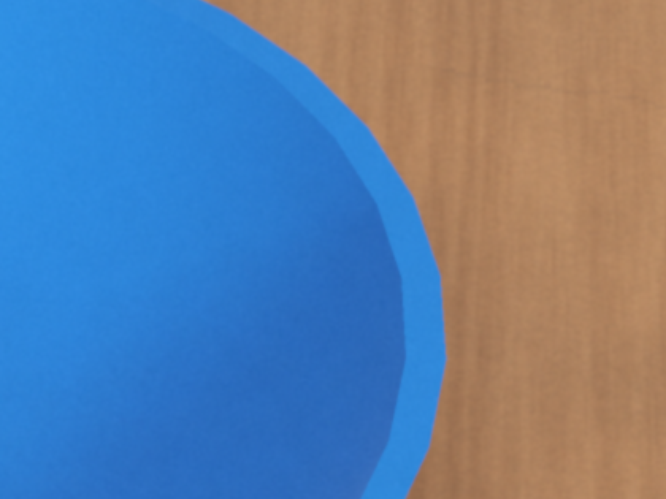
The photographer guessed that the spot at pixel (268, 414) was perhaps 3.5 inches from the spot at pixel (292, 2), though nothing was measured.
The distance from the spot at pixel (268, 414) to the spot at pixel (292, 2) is 2.7 inches.
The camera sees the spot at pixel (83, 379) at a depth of 11.2 inches.
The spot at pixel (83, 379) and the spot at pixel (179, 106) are 1 inch apart.
